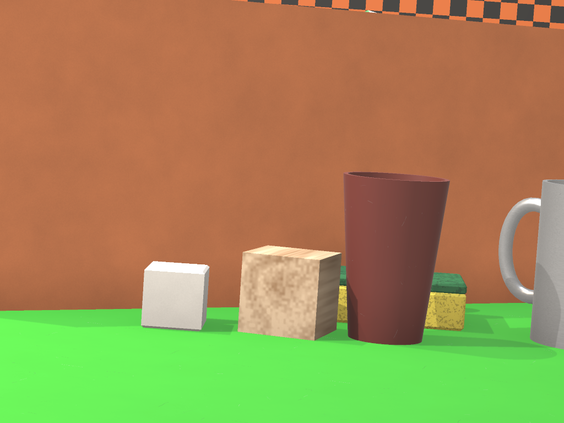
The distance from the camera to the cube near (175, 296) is 1062 millimeters.
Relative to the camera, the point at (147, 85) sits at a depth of 1129 millimeters.
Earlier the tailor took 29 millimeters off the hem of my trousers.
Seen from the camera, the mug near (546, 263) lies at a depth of 1102 millimeters.
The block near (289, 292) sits 1061 millimeters from the camera.
